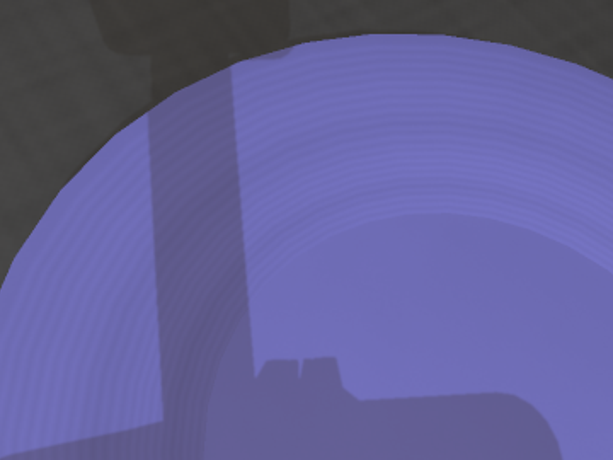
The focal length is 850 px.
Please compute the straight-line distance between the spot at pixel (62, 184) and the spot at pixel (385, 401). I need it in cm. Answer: 8.8 cm
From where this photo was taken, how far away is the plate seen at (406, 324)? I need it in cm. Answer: 18.8 cm
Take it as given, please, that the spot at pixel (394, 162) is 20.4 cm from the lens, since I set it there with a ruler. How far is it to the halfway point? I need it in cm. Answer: 10.2 cm
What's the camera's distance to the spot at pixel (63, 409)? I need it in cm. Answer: 15.5 cm
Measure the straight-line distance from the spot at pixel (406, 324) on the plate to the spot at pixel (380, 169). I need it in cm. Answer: 3.8 cm
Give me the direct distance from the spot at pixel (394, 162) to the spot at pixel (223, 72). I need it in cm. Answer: 4.5 cm
